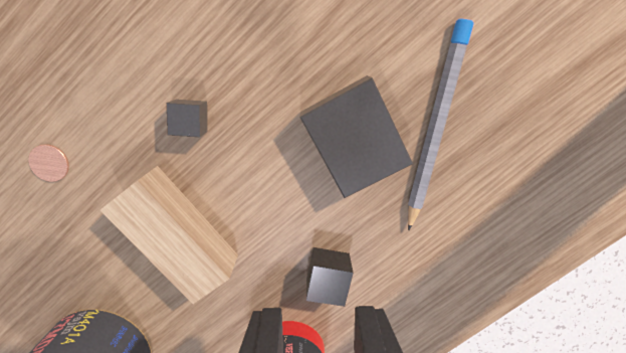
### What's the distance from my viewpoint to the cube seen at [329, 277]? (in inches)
roughly 9.5 inches

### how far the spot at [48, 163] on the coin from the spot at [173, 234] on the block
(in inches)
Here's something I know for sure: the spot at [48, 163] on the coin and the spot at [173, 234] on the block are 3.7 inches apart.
3.7 inches

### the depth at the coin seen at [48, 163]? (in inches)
roughly 9.4 inches

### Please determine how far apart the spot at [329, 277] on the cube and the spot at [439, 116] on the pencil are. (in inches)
roughly 4.6 inches

